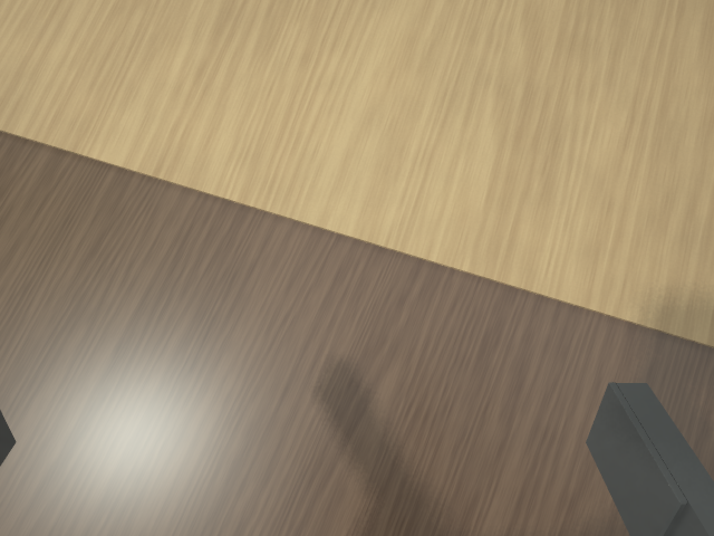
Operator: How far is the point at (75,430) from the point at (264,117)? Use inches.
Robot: 6
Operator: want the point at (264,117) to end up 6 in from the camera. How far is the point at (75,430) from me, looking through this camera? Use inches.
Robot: 8
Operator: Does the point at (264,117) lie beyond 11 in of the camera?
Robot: No
